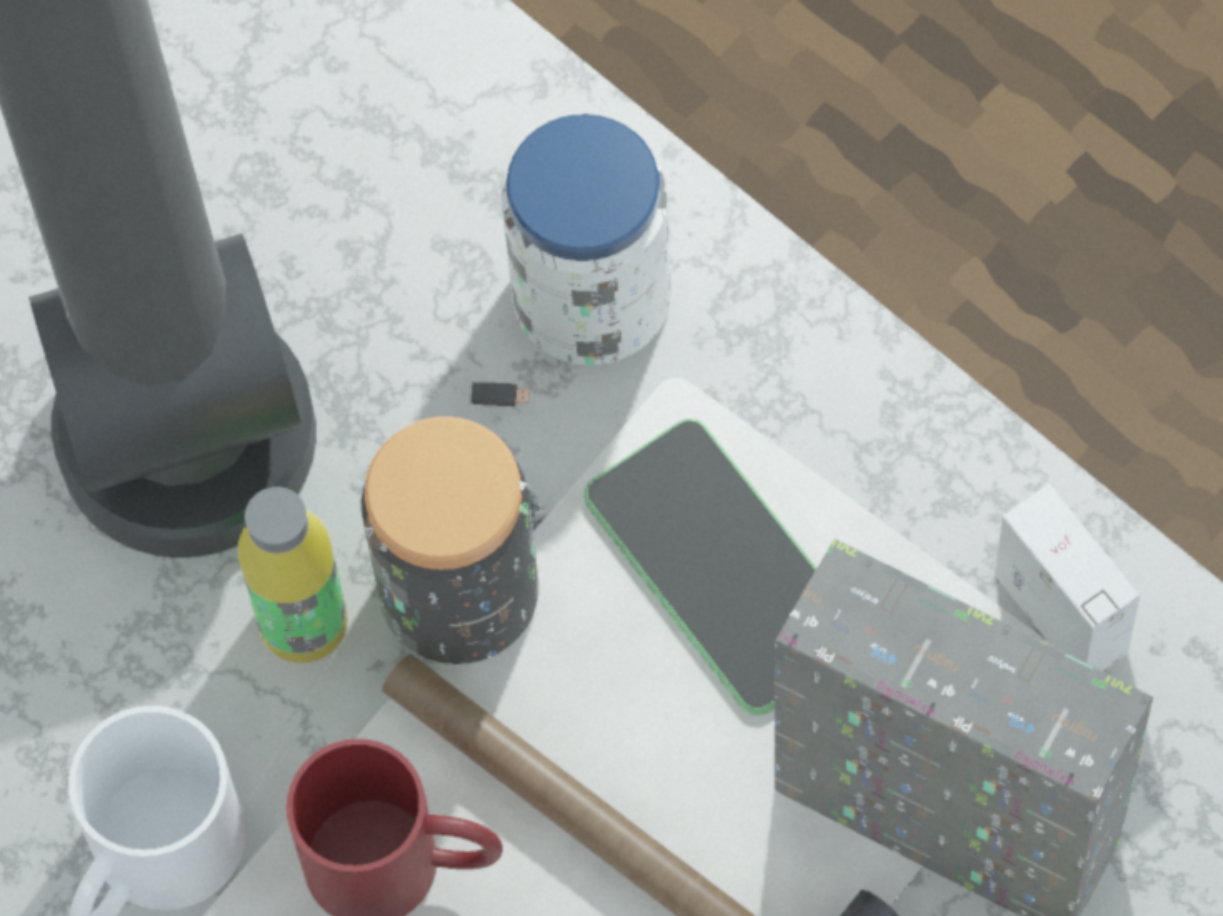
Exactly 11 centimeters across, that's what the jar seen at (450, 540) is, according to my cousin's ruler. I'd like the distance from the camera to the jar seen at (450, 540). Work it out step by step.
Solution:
Real size = 11.0 cm (as stated)
Endpoints: (370, 552), (532, 529)
Size in the image = √((532 − 370)² + (552 − 529)²) = 164 px
Focal length ≈ 4670 px
Depth = focal length × real size / size in the image = 4670 × 11.0 / 164 = 313.2 cm
